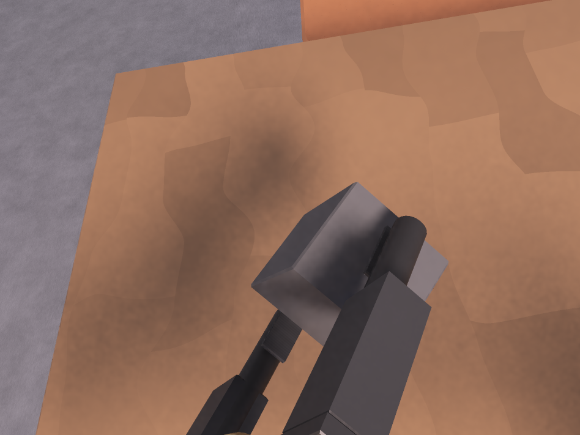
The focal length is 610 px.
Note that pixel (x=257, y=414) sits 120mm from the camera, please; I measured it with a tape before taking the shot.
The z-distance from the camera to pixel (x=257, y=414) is 120mm.
